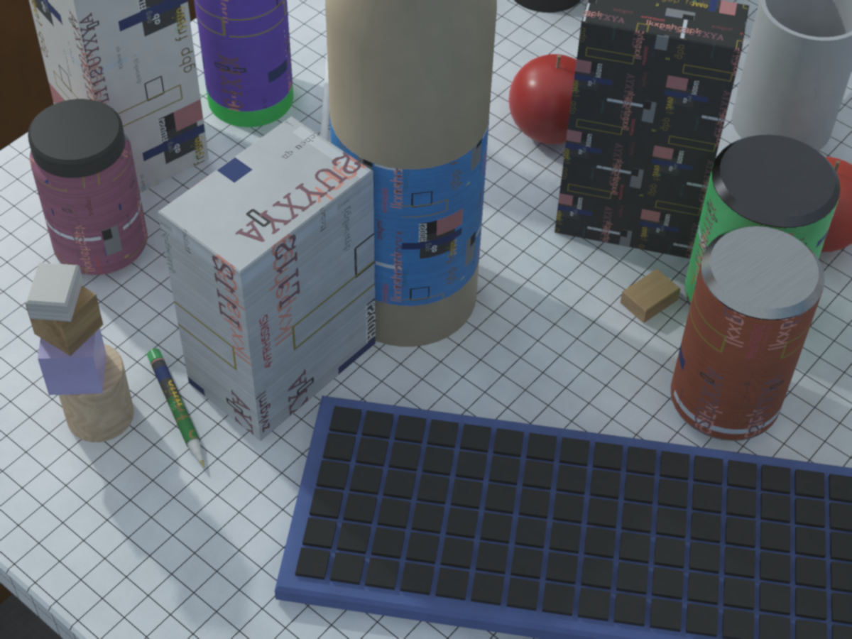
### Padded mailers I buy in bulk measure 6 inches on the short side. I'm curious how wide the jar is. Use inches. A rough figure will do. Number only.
2

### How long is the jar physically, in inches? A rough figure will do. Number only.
4

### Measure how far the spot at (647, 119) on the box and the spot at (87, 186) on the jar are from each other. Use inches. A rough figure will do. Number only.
13

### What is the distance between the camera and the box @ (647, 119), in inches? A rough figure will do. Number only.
35

